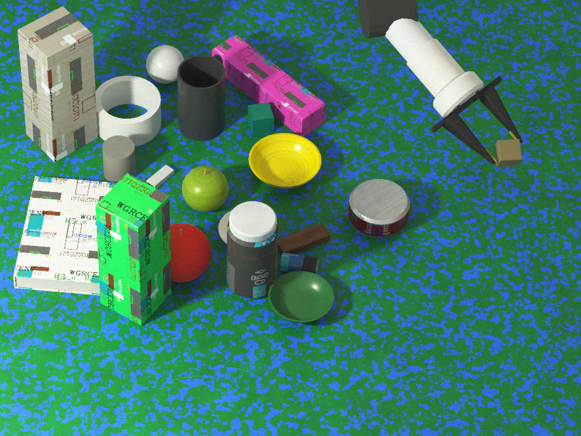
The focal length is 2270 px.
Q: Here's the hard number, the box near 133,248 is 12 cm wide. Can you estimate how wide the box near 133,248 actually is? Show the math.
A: Real span = 12.0 cm (as stated)
Answer: 12.0 cm
